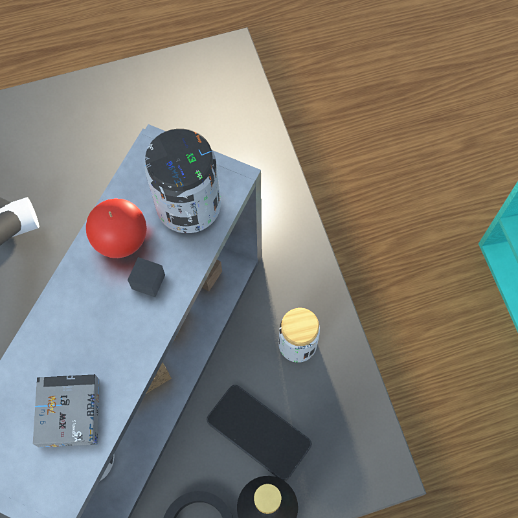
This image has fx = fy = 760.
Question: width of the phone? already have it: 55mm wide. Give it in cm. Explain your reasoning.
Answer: Physical size ≈ 5.5 cm (from the question)
No estimate is needed, so the answer is 5.5 cm.
